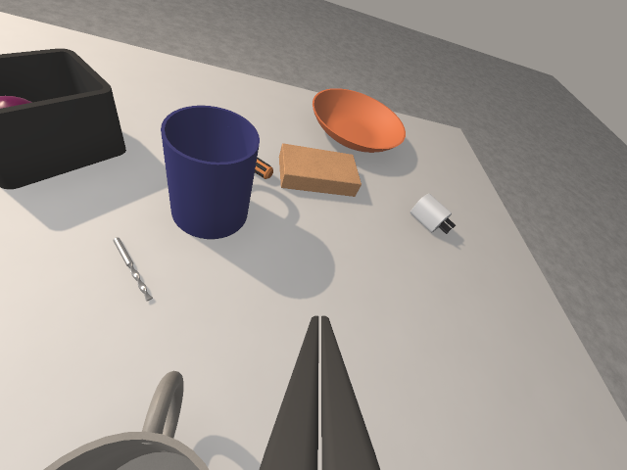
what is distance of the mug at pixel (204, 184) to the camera Approximately 27.4 centimeters
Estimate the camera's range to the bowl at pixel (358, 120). Approximately 57.4 centimeters
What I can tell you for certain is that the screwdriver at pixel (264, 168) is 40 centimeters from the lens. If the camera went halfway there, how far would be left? 20 centimeters
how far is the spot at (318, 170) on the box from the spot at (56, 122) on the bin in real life Approximately 28.3 centimeters
